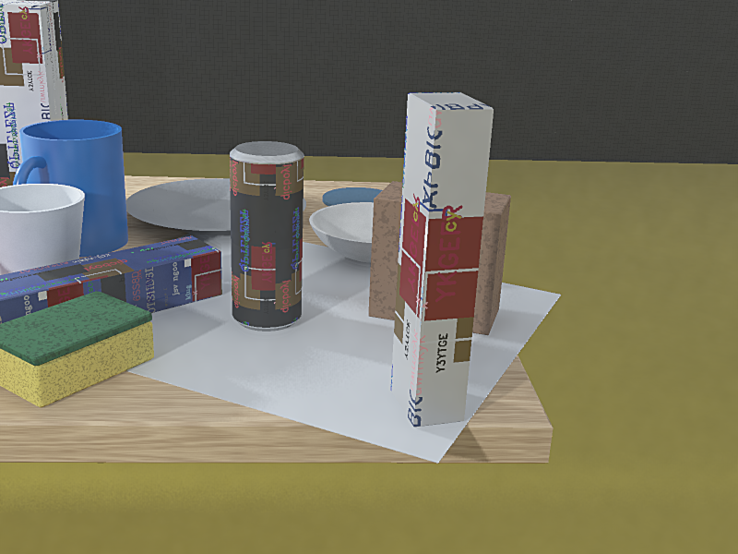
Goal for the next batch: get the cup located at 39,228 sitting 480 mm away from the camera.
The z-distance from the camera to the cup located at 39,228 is 653 mm.
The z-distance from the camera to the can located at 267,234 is 623 mm.
